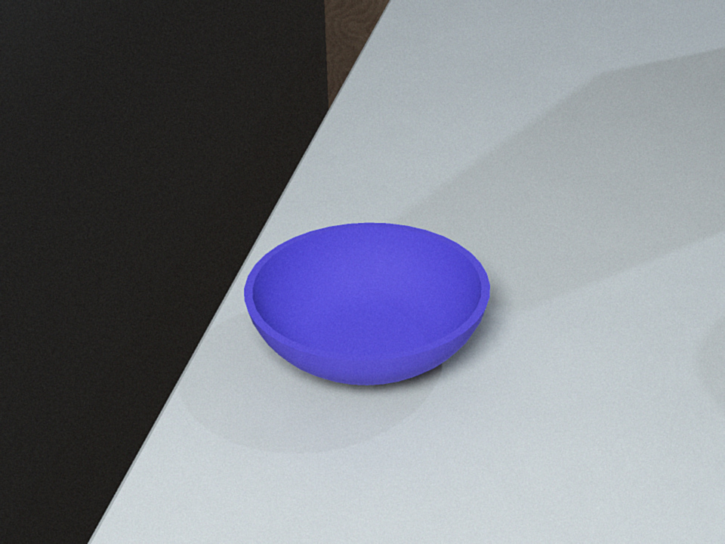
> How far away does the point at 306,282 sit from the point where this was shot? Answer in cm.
Roughly 52.2cm
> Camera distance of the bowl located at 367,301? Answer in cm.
Roughly 52.4cm
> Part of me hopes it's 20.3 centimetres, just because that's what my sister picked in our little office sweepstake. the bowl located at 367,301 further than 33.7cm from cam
Yes
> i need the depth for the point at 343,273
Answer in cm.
Roughly 52.8cm
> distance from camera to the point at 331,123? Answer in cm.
Roughly 65.4cm
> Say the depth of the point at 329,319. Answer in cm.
Roughly 51.6cm
